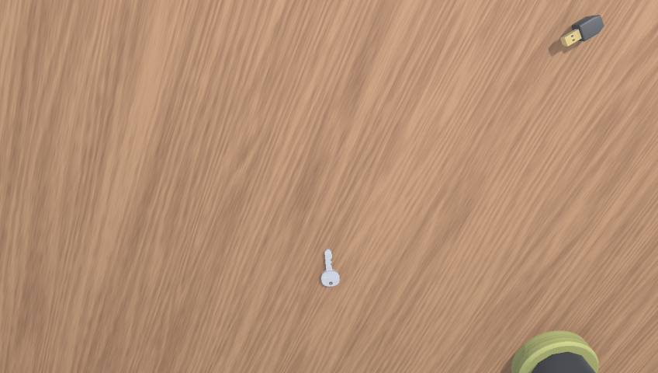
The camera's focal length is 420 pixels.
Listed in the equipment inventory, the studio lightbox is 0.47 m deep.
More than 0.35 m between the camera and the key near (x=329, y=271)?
yes
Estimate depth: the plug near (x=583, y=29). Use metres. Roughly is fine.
The camera is separated from the plug near (x=583, y=29) by 0.33 m.
